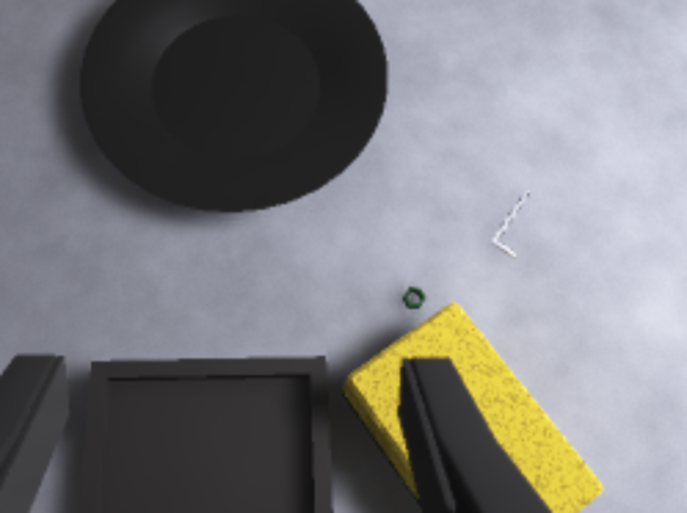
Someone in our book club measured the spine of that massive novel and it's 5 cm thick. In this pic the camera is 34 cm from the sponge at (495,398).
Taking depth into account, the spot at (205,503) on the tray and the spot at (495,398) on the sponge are 14 cm apart.
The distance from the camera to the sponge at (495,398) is 34 cm.
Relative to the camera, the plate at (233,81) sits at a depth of 42 cm.
